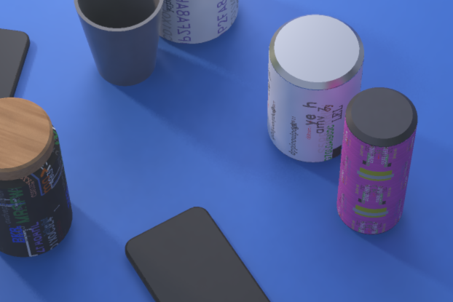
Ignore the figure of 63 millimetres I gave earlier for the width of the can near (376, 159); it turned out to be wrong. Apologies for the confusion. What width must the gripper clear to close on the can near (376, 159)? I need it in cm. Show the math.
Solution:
Distance ≈ 109.8 cm
Edges: (341, 157), (410, 164)
Size in pixels = √((410 − 341)² + (164 − 157)²) = 69 px
Focal length ≈ 1470 px
Physical size = distance × size in pixels / focal length = 109.8 × 69 / 1470 = 5.2 cm
